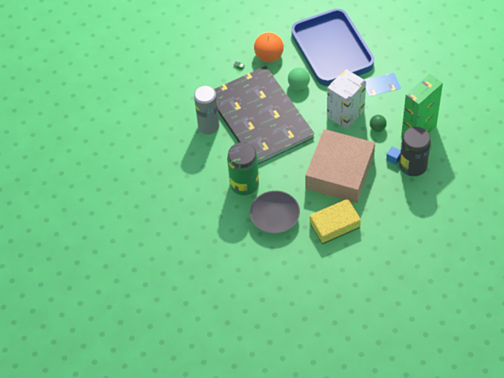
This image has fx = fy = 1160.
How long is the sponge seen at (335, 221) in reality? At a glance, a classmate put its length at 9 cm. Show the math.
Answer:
Depth ~ 266.7 cm
Endpoints: (314, 230), (356, 212)
Size in pixels = sqrt((356 - 314)**2 + (230 - 212)**2) = 46 px
Actual size = depth * size in pixels / focal length = 266.7 * 46 / 1160 = 10.6 cm
